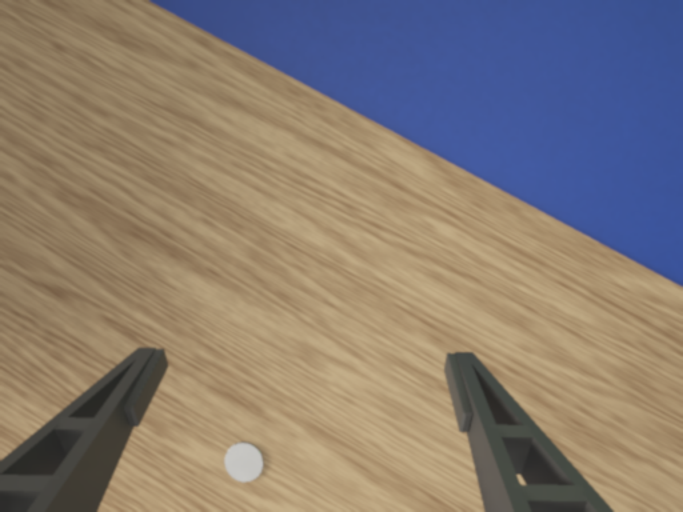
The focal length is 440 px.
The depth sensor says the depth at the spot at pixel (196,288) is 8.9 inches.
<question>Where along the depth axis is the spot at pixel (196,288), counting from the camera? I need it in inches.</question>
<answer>8.9 inches</answer>
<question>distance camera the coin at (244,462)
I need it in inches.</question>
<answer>8.8 inches</answer>
